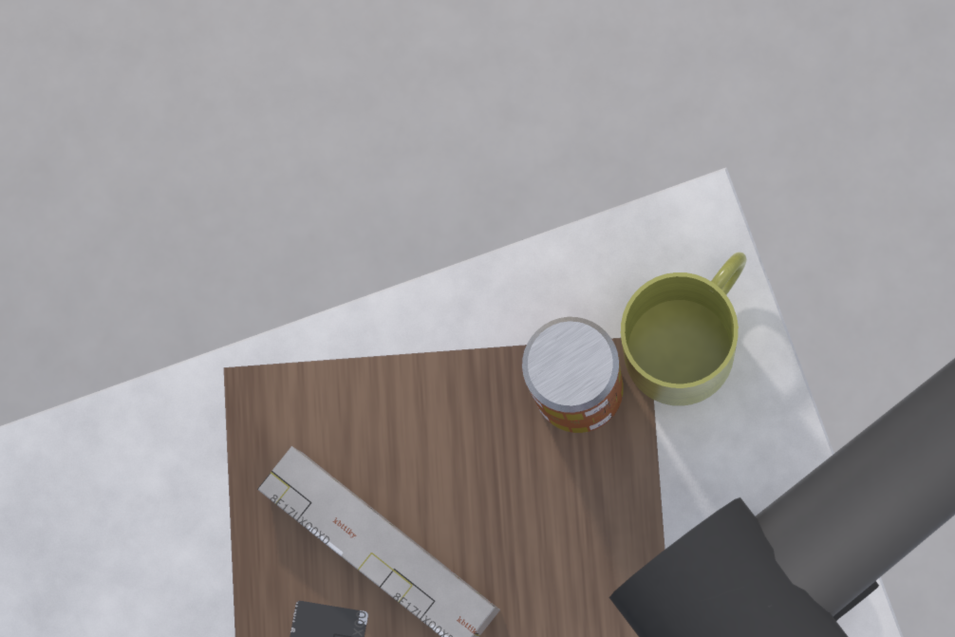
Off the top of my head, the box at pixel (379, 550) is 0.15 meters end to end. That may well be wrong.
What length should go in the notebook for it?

0.19 meters

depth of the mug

1.44 meters

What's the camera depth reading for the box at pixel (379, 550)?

1.38 meters

